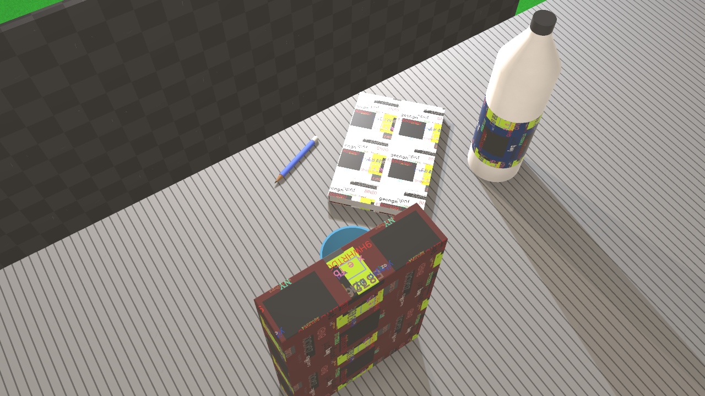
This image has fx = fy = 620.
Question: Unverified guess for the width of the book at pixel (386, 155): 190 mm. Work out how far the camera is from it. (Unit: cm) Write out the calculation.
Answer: Real size: about 15.1 cm
Endpoints: (343, 146), (432, 165)
Apparent size = sqrt((432 - 343)^2 + (165 - 146)^2) = 91 px
Distance from the camera = focal length * real size / apparent size = 620 * 15.1 / 91 = 102.9 cm
